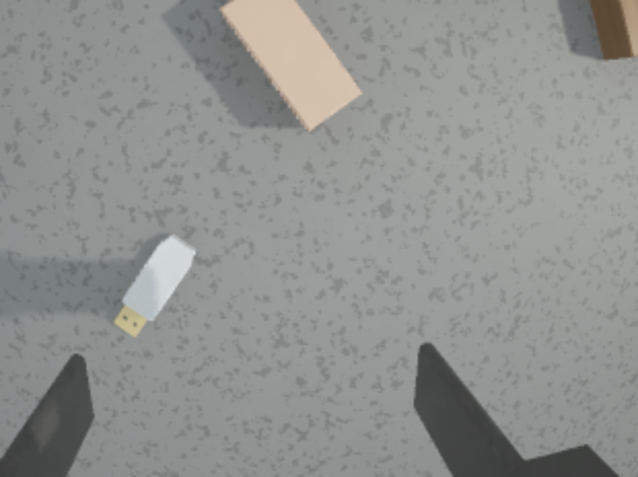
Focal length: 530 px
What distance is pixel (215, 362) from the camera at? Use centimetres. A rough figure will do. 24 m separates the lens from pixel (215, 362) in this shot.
That 24 m doesn't fit this picture. I'd estimate 24cm.

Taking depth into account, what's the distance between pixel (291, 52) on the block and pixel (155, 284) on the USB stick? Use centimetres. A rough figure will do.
Roughly 11cm in a straight line.

